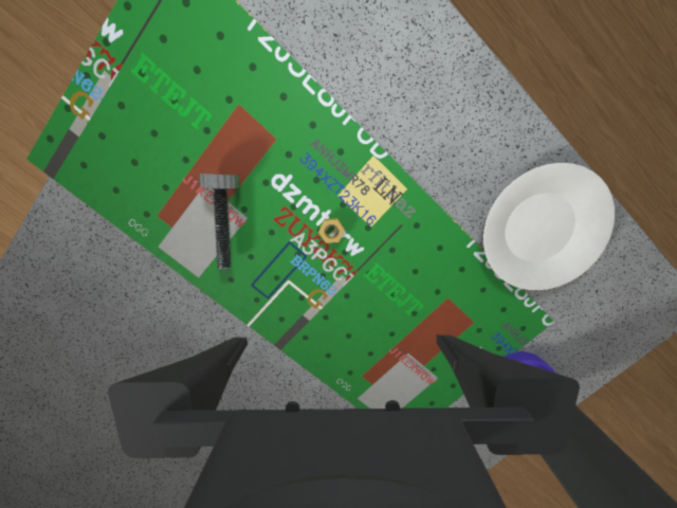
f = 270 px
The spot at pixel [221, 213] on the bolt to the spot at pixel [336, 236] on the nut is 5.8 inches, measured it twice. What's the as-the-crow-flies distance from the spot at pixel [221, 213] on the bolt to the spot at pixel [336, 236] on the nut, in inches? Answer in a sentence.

No need to estimate: it's 5.8 inches.

